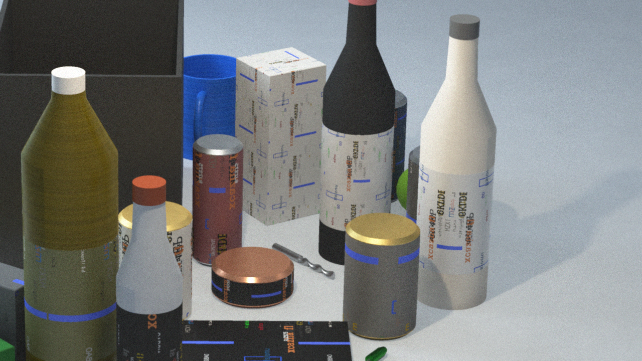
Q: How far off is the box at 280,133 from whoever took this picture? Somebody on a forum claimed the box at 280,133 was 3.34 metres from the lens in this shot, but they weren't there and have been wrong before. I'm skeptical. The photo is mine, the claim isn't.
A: The distance between the lens and the box at 280,133 is 2.47 metres.
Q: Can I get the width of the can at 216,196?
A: In reality, the can at 216,196 is 0.05 metres wide.
